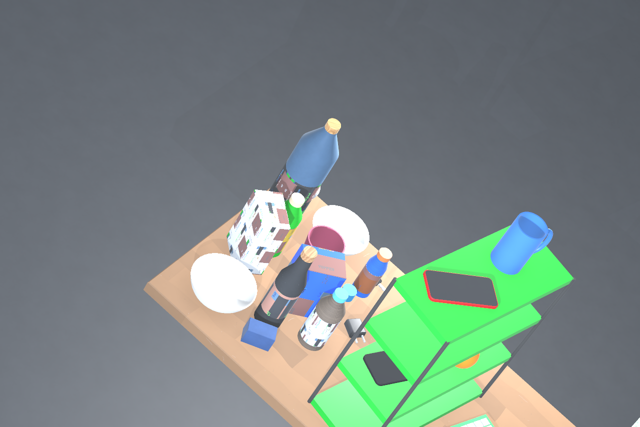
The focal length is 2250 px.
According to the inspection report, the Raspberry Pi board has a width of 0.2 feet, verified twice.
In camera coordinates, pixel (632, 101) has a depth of 22.5 feet.
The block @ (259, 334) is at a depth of 14.9 feet.
